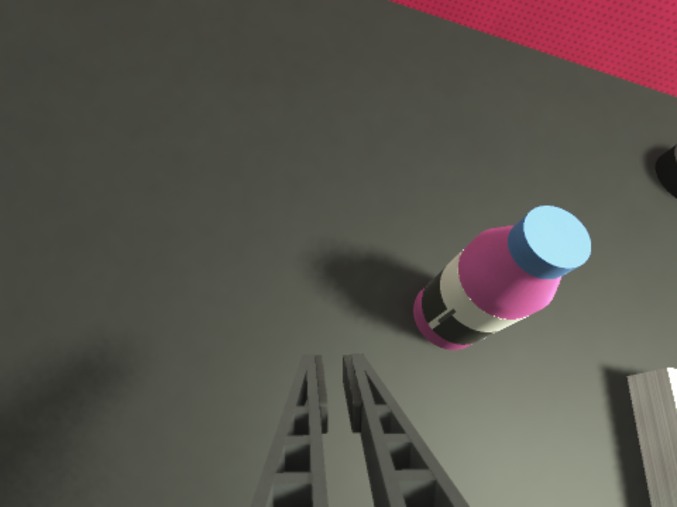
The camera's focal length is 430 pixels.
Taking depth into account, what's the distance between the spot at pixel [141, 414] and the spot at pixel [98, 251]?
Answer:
10.6 centimeters
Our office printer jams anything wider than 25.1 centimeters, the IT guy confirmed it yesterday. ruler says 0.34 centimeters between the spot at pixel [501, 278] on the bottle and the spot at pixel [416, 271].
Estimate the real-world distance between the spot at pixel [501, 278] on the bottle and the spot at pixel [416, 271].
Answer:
0.34 centimeters can't be right. It looks like about 10 centimeters.
